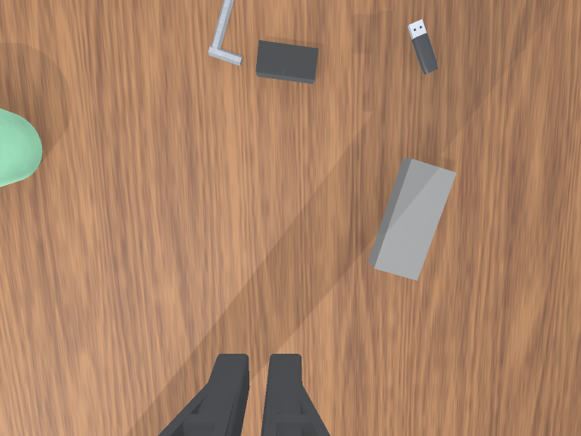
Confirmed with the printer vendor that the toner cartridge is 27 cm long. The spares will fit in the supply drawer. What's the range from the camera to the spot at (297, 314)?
37.2 cm
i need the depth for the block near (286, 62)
31.5 cm
